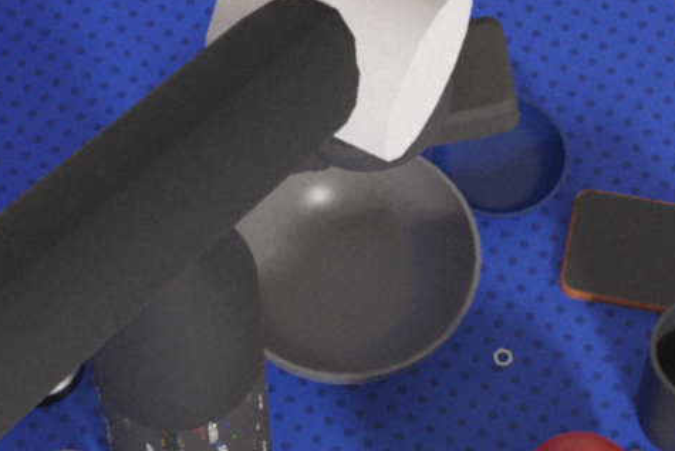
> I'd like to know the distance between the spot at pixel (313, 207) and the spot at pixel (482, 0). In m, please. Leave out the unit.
0.18
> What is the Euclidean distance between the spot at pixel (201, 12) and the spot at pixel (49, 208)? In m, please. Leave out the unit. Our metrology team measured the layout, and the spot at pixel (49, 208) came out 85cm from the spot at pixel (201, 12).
0.85
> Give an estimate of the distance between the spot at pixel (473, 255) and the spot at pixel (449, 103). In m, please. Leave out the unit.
0.475
